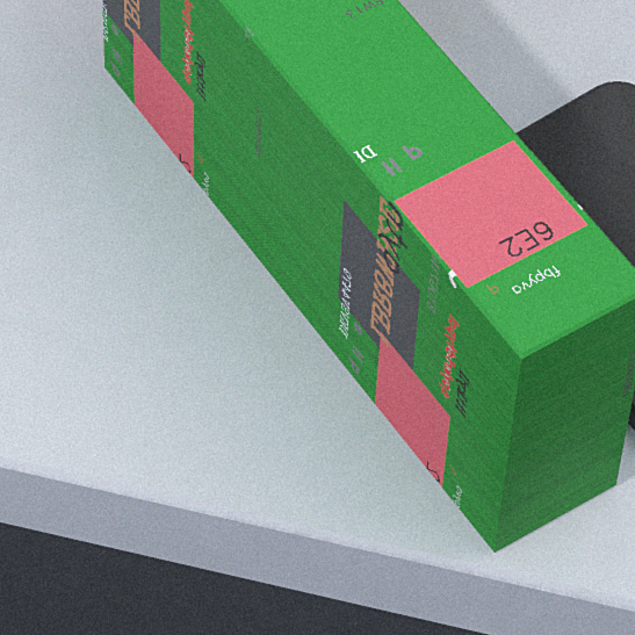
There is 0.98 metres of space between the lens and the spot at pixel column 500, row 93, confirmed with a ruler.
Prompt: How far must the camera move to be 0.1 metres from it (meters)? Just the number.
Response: 0.88

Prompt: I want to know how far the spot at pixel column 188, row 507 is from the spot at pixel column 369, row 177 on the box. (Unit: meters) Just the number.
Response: 0.11

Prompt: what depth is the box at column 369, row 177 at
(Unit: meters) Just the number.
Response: 0.845

